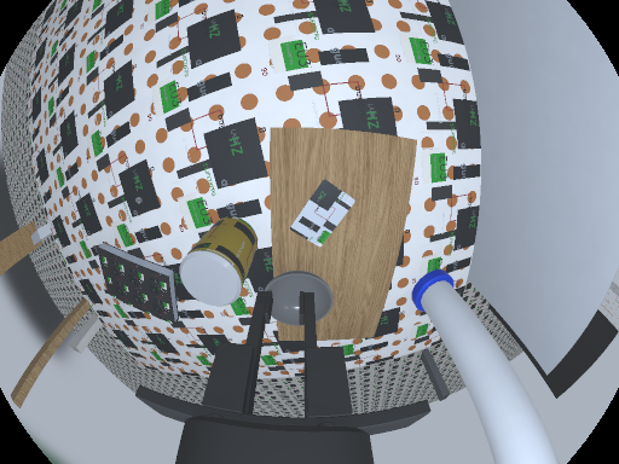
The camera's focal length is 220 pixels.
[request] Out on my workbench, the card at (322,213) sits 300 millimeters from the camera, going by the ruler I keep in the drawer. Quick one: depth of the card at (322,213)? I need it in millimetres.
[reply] 300 millimeters.
